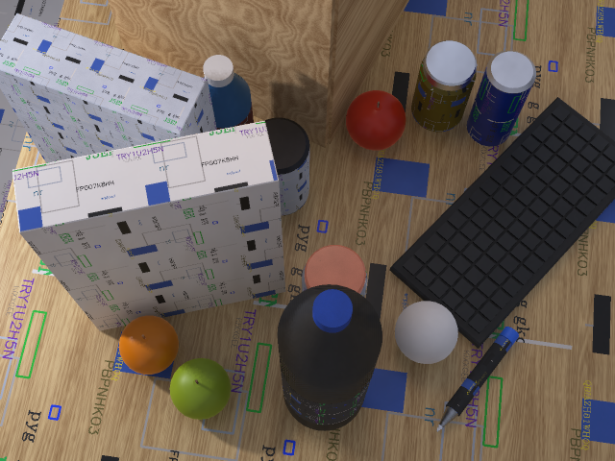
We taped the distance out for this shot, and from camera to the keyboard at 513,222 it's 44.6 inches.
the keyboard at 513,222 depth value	44.6 inches
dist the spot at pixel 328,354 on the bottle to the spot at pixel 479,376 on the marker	13.1 inches
